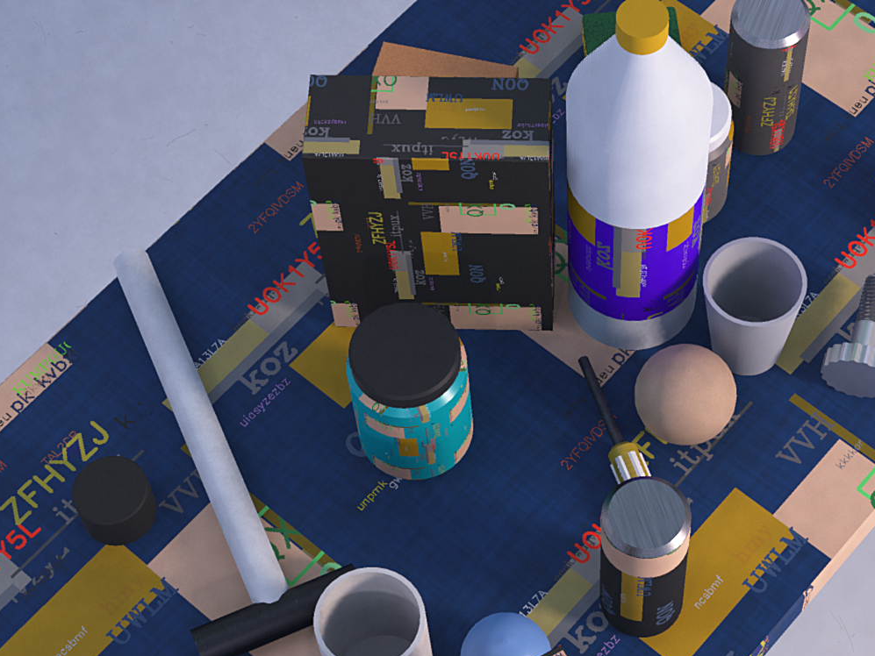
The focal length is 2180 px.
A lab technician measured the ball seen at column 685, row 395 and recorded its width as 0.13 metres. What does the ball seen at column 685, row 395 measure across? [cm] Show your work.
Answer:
Actual size ≈ 13.0 cm (your figure)
Answer: 13.0 cm
